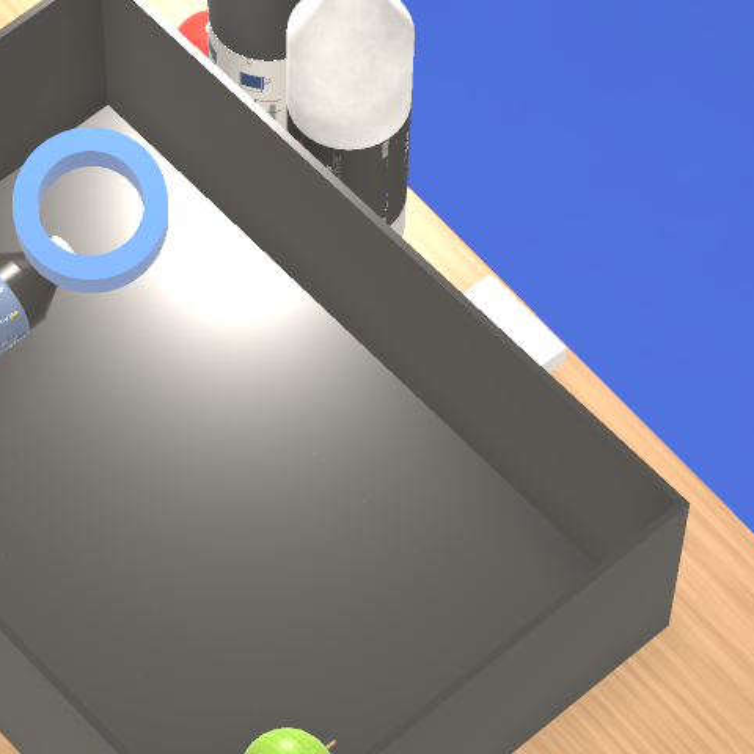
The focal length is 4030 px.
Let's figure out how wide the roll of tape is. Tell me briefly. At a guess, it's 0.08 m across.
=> 0.11 m, roughly.
